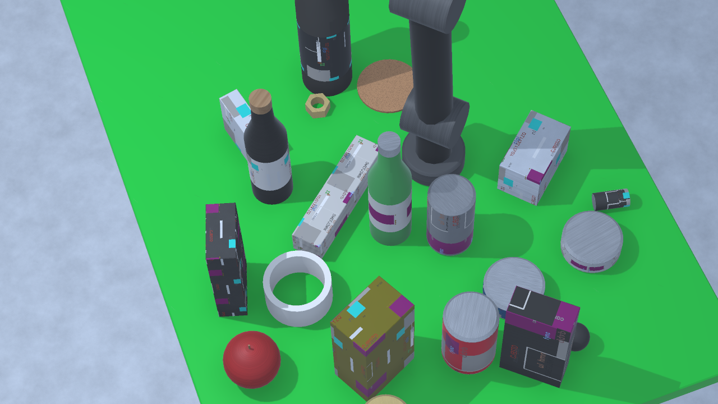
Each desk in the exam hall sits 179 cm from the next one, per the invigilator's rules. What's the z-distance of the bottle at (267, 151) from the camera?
around 217 cm
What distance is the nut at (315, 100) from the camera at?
around 237 cm
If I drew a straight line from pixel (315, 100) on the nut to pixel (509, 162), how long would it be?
around 32 cm
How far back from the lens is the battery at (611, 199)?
around 225 cm
